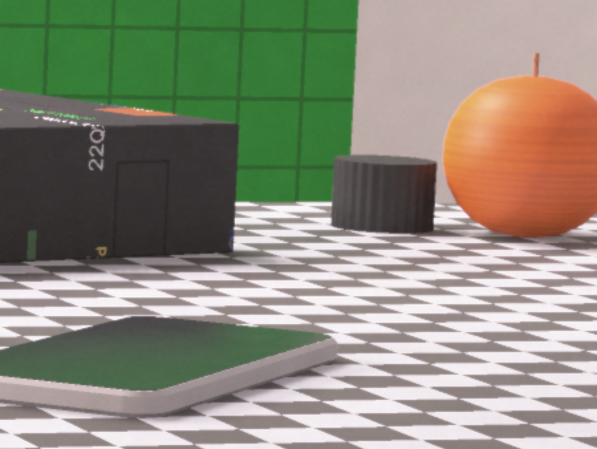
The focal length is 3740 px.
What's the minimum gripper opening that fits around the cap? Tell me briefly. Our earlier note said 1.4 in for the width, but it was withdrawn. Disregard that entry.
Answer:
Looks like 1.7 in.
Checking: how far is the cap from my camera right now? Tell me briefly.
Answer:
It's about 63.4 in away.
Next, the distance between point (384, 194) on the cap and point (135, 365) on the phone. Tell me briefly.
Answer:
Roughly 19.4 in.
